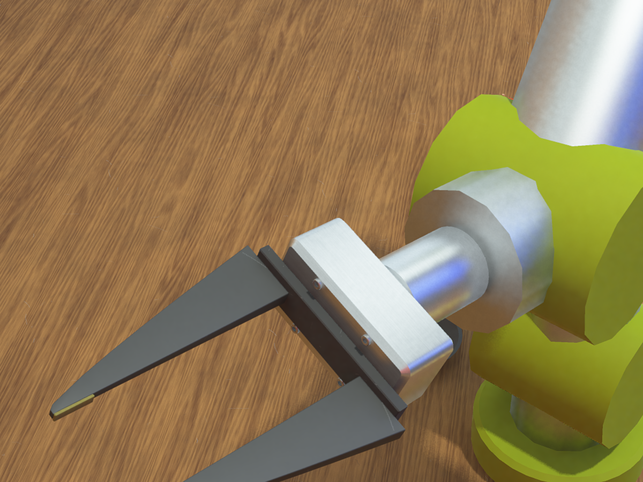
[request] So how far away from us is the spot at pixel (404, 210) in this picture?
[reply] 111.3 centimetres from the camera.
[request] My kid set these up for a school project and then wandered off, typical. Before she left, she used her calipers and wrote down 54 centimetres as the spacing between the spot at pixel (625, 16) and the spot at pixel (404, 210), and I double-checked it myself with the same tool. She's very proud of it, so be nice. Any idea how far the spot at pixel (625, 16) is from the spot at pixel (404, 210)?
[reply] 54 centimetres
